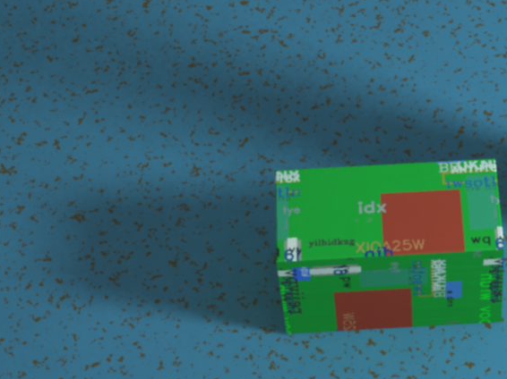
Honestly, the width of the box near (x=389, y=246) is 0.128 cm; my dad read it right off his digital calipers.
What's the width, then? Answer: Roughly 0.128 meters. The 0.128 cm figure must have the wrong number or unit.
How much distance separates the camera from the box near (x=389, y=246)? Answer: 1.012 meters
